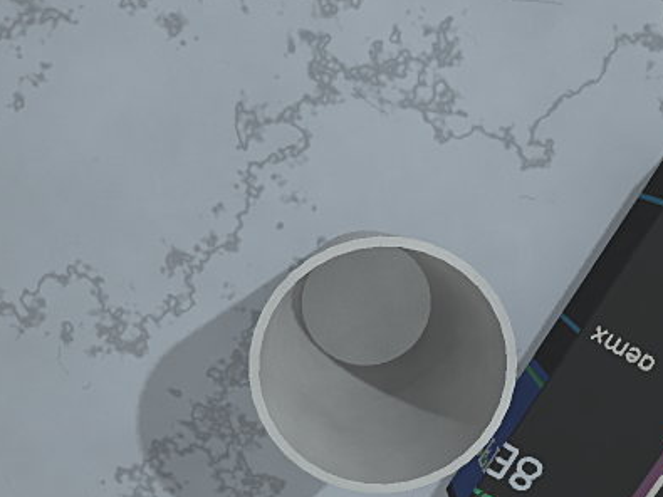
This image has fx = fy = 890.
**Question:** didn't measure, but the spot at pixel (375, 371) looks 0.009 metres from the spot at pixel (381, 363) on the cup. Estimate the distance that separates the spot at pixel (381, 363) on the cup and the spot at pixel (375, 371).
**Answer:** 0.007 metres

